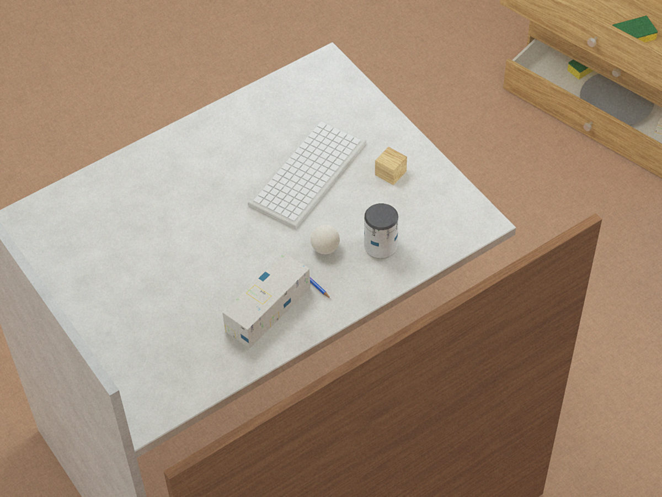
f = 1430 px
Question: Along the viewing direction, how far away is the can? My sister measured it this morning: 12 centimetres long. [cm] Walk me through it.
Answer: Real size ~ 12.0 cm (from the question)
Edge pixels: (381, 203), (381, 258)
Size in pixels = 258 - 203 = 55 px
Depth = focal length * real size / size in pixels = 1430 * 12.0 / 55 = 312.0 cm
